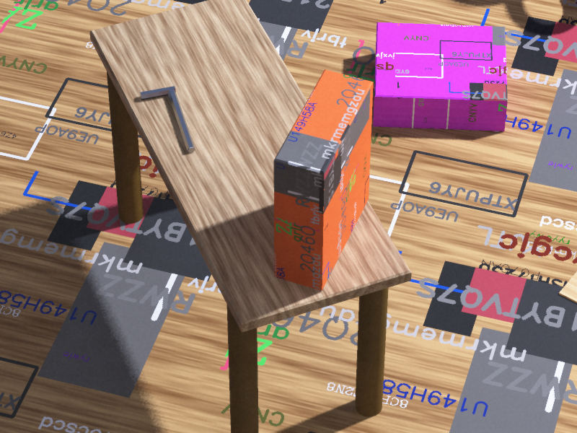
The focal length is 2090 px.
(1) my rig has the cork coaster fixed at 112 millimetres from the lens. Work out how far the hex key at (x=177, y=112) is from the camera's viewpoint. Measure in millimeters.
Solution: 1114 millimetres
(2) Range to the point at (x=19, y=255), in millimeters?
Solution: 1224 millimetres
